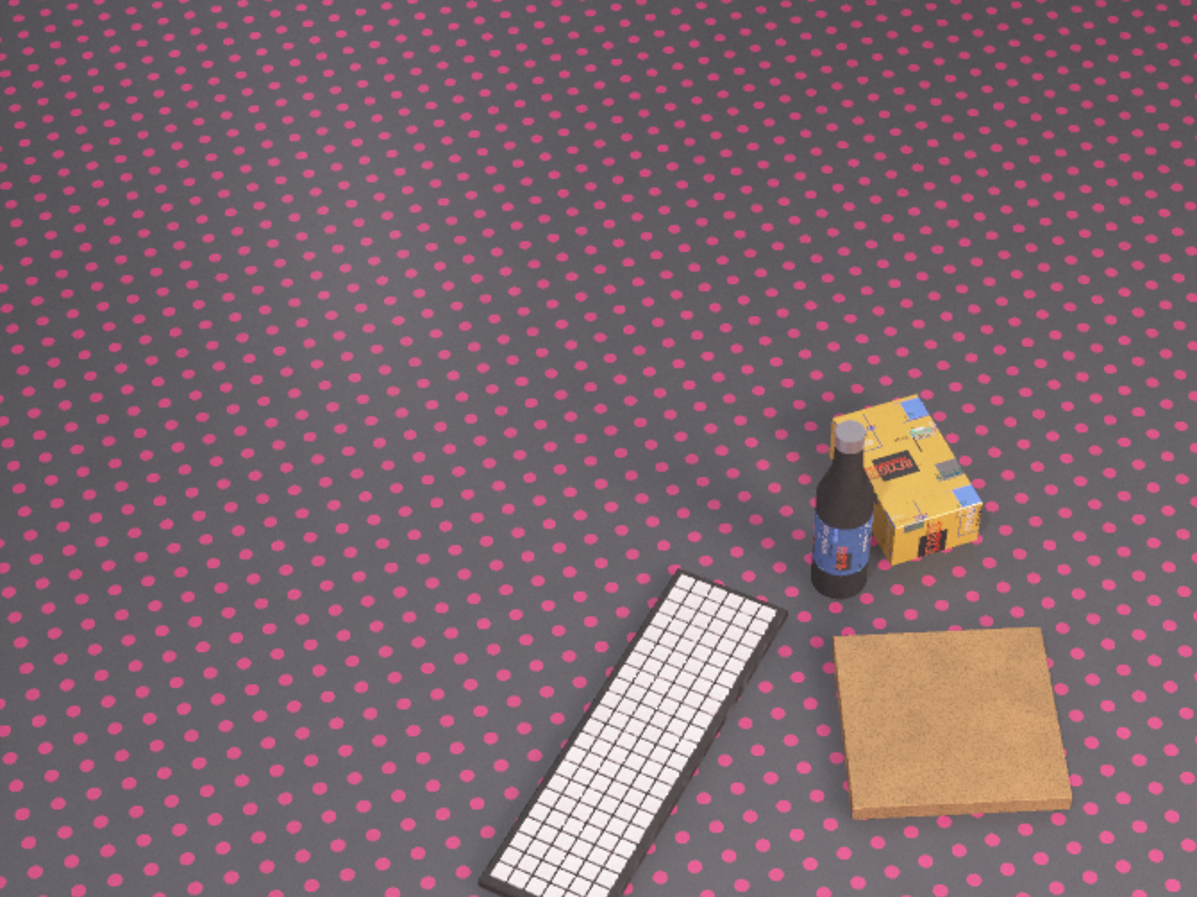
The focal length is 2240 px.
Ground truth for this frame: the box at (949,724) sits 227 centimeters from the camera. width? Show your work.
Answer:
Distance from the camera ≈ 227.0 cm (as stated)
Edges: (842, 728), (1056, 717)
Size in pixels = sqrt((1056 - 842)^2 + (728 - 717)^2) = 214 px
Physical size = distance from the camera * size in pixels / focal length = 227.0 * 214 / 2240 = 21.7 cm
